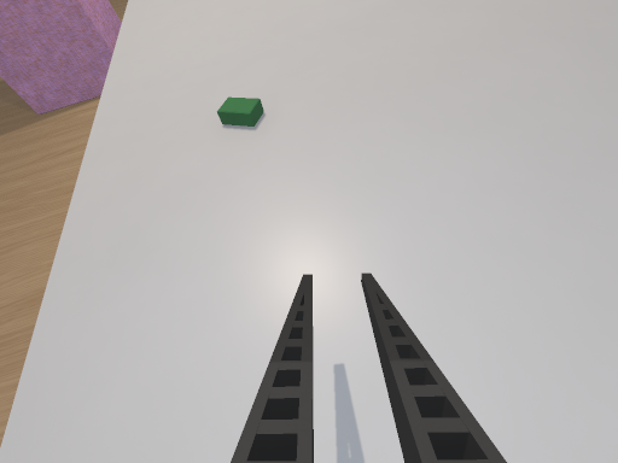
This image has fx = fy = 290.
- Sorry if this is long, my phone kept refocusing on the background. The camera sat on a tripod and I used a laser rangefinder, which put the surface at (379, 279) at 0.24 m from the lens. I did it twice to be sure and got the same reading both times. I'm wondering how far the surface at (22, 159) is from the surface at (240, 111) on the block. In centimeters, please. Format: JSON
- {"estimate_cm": 250.1}
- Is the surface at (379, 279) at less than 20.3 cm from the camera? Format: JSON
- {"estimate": false}
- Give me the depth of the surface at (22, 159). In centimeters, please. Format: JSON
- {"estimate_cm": 200.6}
